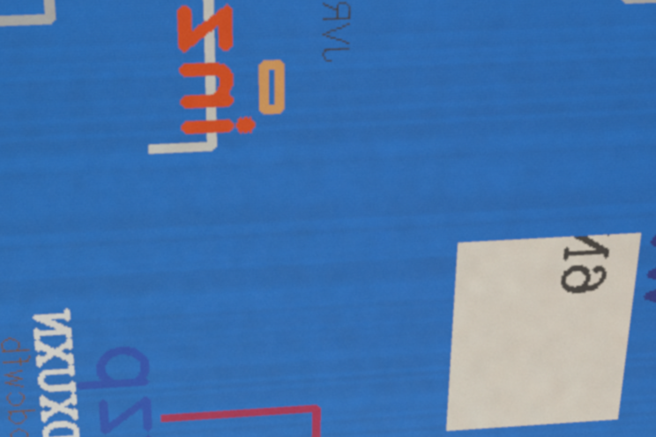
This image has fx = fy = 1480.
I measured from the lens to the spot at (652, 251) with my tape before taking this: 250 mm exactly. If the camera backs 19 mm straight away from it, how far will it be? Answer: 269 mm
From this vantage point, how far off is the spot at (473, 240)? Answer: 244 mm
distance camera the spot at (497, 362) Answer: 255 mm
